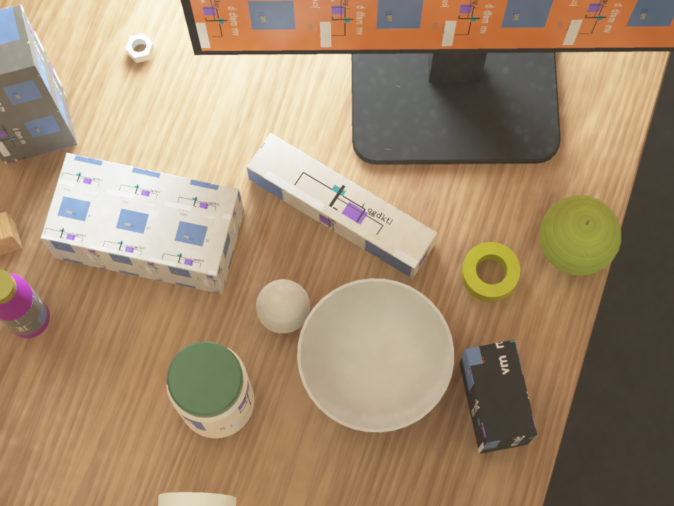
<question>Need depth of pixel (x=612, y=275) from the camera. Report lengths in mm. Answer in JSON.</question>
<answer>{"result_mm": 2173}</answer>
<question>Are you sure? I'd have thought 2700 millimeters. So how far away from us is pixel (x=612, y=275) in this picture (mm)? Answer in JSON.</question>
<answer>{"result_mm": 2173}</answer>
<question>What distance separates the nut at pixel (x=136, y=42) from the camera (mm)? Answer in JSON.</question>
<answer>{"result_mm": 1373}</answer>
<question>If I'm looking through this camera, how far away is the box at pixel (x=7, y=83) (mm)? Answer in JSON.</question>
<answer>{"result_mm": 1176}</answer>
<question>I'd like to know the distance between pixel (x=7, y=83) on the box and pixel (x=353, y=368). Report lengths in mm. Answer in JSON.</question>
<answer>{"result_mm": 433}</answer>
